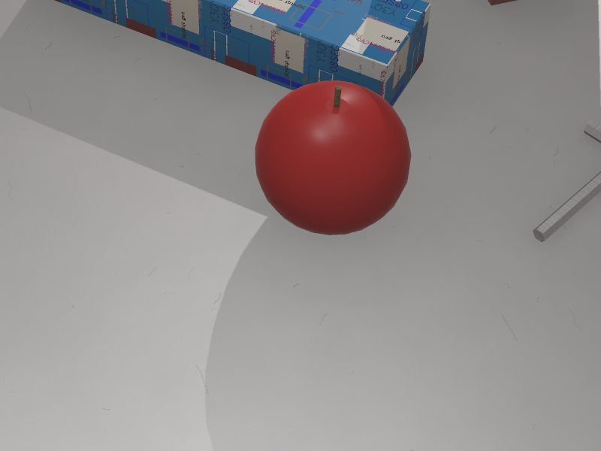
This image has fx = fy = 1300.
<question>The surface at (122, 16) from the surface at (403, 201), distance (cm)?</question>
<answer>17.1</answer>
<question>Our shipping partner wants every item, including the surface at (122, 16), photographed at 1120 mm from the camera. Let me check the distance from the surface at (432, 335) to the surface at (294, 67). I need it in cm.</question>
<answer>15.1</answer>
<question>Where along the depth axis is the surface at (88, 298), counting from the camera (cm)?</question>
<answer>52.8</answer>
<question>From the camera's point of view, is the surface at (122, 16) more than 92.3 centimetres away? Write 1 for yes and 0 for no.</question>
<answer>0</answer>
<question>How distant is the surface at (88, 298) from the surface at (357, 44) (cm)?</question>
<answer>16.5</answer>
